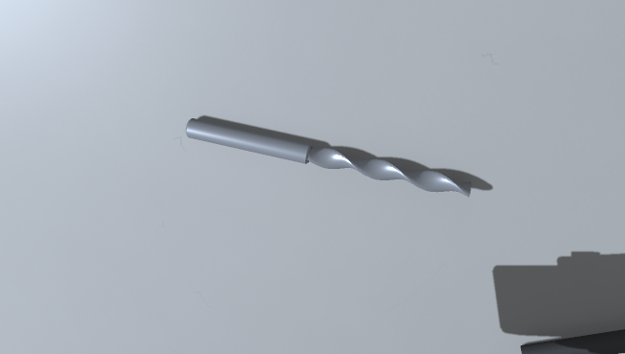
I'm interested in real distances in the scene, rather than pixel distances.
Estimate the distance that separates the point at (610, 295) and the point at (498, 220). 3.8 cm
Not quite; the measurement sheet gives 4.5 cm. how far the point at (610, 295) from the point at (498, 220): 4.5 cm
